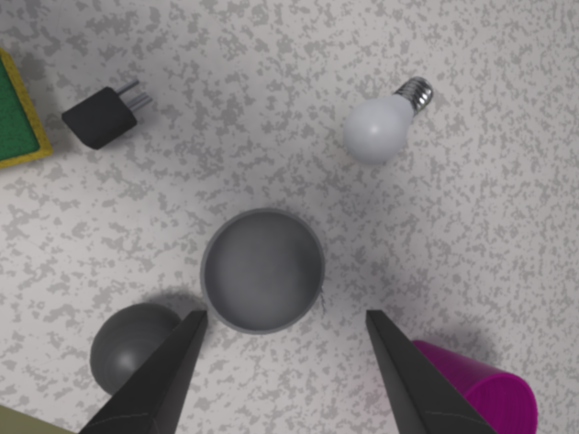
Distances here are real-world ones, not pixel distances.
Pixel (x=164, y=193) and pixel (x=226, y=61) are 10.7 cm apart.
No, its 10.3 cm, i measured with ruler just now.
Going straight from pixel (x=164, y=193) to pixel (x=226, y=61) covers 10.3 cm.
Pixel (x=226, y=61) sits 22.5 cm from the camera.
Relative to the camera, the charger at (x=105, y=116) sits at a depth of 18.1 cm.
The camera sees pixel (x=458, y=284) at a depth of 30.3 cm.
